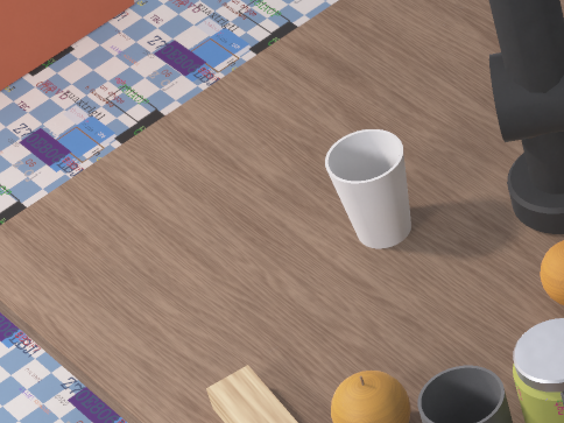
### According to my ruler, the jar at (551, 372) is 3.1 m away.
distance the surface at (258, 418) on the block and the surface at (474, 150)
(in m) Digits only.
0.47

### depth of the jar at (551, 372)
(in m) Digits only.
3.1

